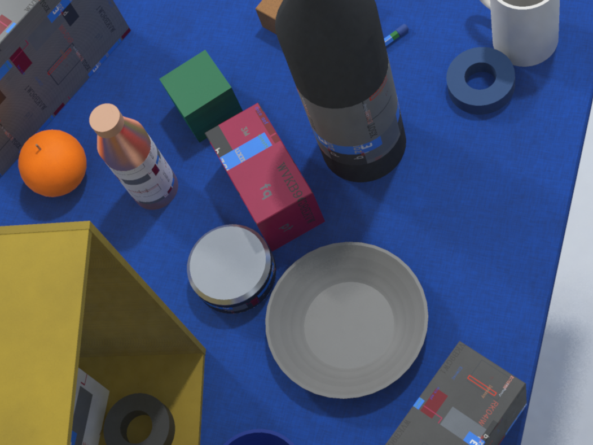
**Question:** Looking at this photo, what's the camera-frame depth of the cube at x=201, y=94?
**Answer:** approximately 45.2 inches

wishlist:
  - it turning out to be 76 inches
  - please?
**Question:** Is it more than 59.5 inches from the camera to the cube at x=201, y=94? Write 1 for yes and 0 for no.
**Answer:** 0

